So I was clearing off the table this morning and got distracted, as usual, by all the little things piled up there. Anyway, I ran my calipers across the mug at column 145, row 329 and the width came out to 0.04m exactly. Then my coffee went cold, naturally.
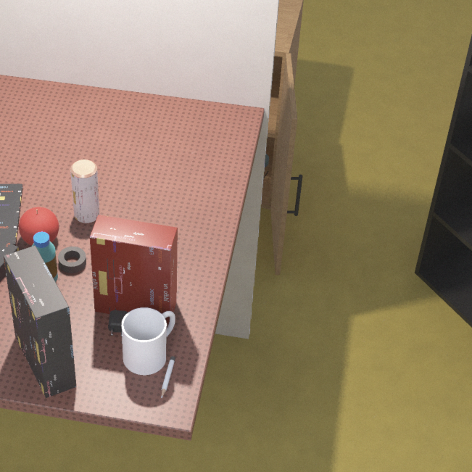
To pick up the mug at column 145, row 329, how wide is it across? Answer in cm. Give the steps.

Real size ≈ 4.0 cm (your figure)
So the width is 4.0 cm.
